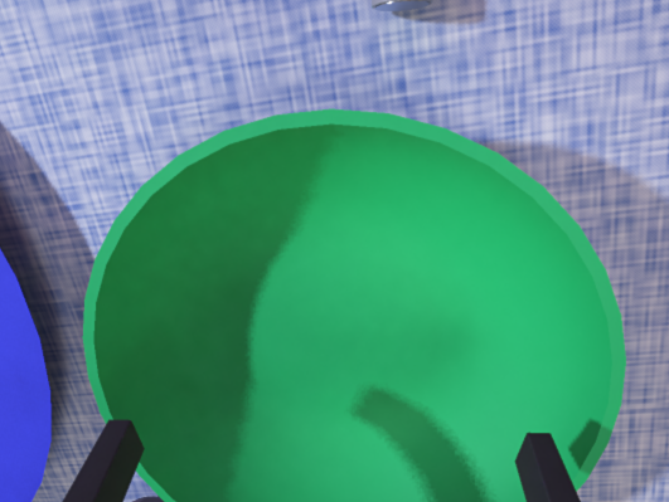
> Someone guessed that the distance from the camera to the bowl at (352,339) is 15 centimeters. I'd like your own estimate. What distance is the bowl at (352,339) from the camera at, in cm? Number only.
14.4
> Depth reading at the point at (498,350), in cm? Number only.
13.5
